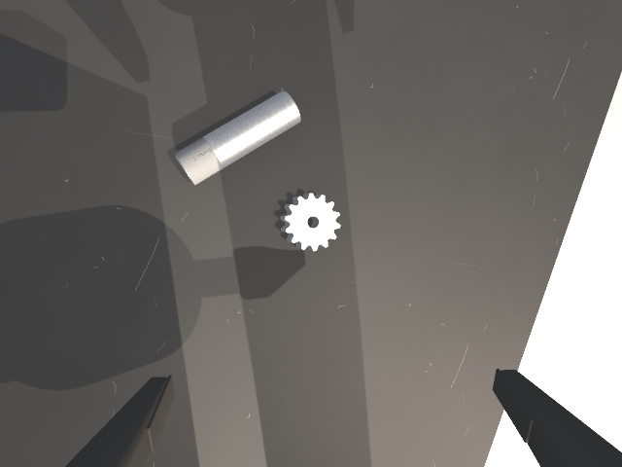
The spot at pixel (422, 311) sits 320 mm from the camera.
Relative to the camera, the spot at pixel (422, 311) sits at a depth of 320 mm.
